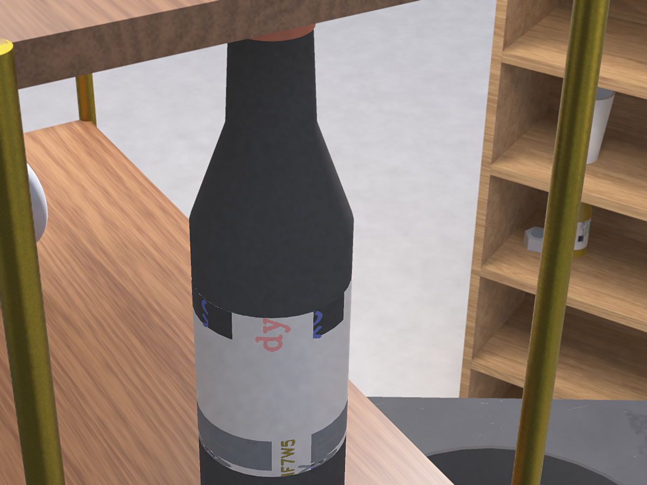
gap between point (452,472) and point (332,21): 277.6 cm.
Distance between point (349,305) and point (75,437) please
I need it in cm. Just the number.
16
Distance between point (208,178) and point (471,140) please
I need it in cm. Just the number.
256.4
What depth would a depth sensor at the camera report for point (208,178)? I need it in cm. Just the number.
43.8
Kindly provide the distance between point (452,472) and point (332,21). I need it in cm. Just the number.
277.6
